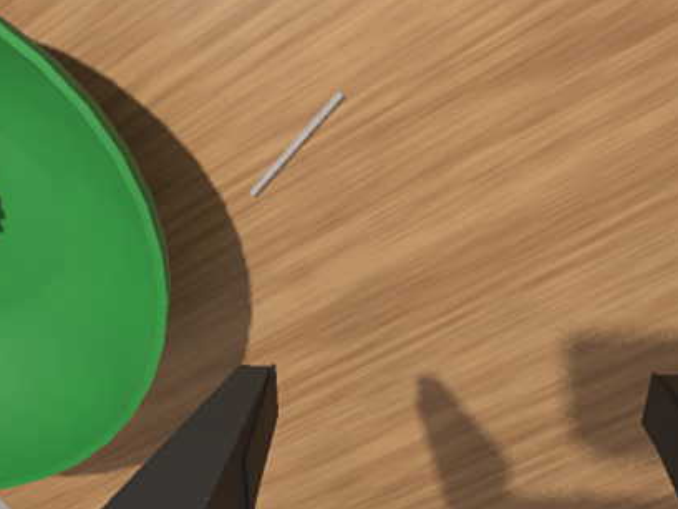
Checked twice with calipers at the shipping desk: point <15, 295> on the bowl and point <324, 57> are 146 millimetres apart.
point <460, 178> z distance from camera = 210 millimetres
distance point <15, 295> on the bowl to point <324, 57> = 146 millimetres
